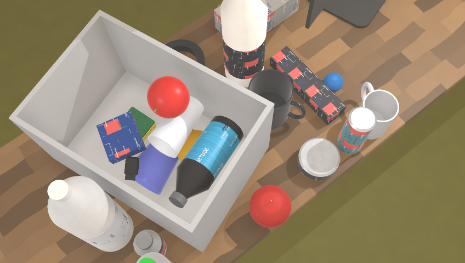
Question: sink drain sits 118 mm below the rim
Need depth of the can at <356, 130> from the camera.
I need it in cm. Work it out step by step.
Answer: True size: about 5.0 cm
Endpoints: (344, 124), (368, 136)
Size in pixels = sqrt((368 - 344)^2 + (136 - 124)^2) = 27 px
Focal length: about 490 px
Distance = focal length * true size / size in pixels = 490 * 5.0 / 27 = 90.7 cm
